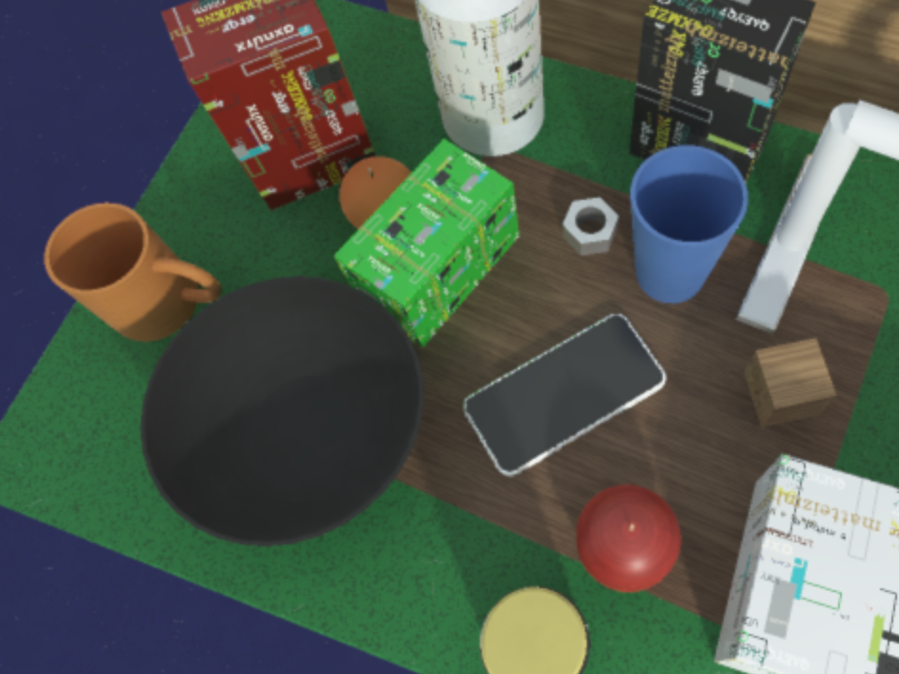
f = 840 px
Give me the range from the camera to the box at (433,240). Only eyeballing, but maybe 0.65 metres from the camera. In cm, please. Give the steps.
Real size ≈ 12.4 cm
Edges: (379, 300), (492, 172)
Apparent size = sqrt((492 - 379)^2 + (300 - 172)^2) = 171 px
Distance from the camera = focal length * real size / apparent size = 840 * 12.4 / 171 = 60.9 cm
